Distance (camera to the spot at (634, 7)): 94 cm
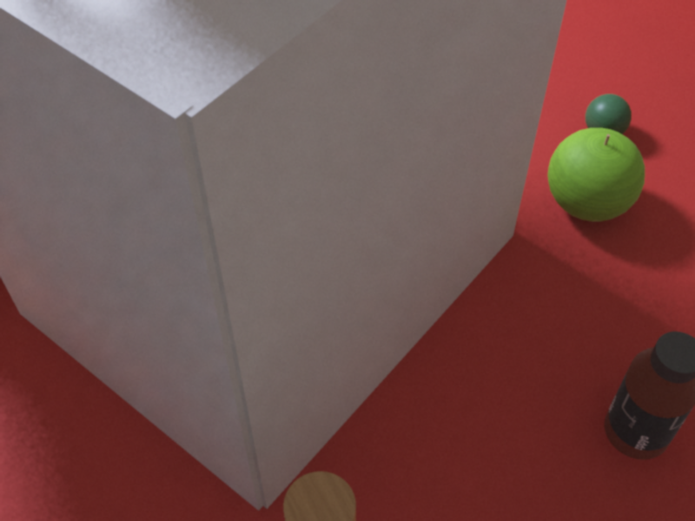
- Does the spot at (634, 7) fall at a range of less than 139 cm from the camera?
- Yes.
